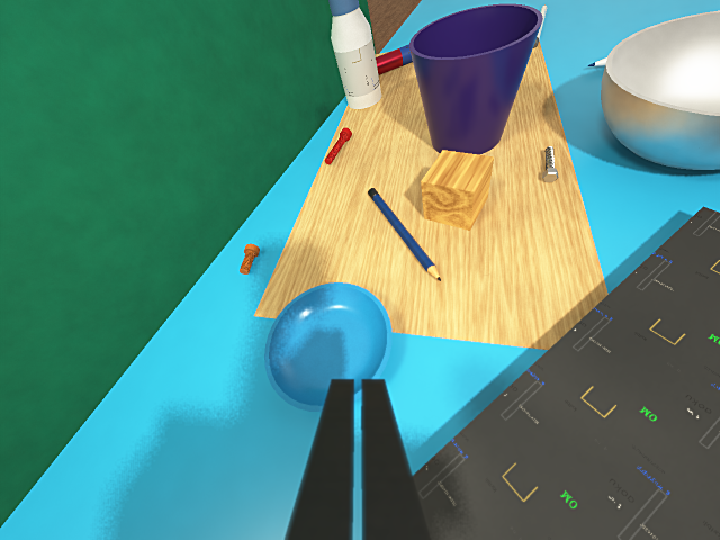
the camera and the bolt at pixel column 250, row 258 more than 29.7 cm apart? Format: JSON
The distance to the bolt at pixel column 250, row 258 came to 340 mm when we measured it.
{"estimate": true}

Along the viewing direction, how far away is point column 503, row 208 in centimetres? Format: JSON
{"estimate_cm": 30.6}

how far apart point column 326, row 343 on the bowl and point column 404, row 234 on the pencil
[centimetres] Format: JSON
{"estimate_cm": 13.6}

